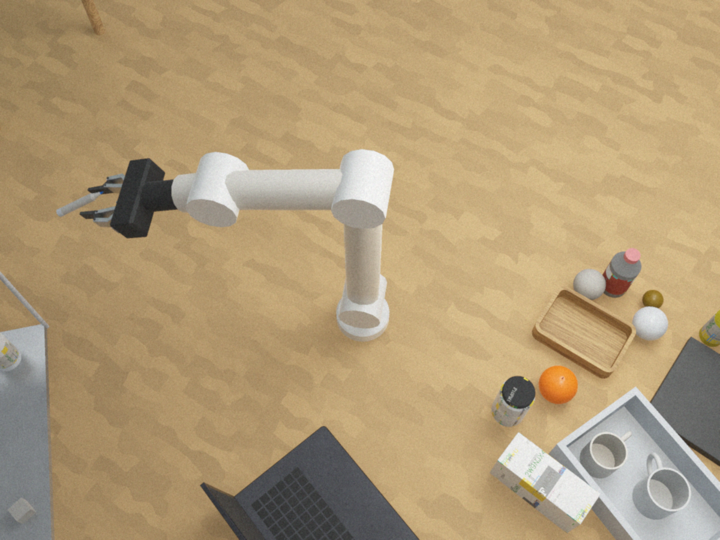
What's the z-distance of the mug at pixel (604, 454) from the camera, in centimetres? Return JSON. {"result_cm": 150}
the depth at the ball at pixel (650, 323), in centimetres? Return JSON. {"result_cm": 156}
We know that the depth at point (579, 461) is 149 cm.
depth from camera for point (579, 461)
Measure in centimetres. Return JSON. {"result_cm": 149}
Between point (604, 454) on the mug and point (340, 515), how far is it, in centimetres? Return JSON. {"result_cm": 52}
